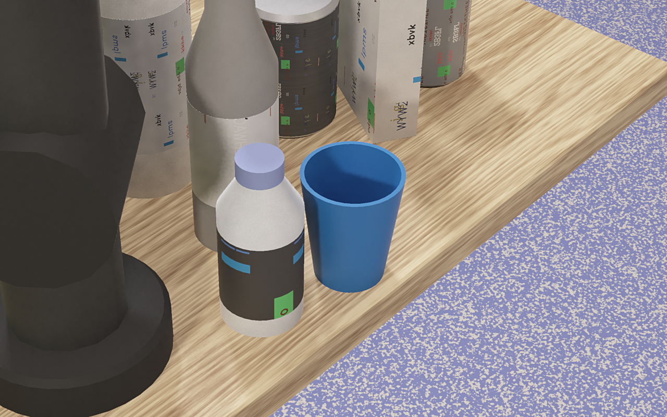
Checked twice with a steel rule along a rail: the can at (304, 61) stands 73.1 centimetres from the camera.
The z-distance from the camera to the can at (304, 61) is 73.1 centimetres.
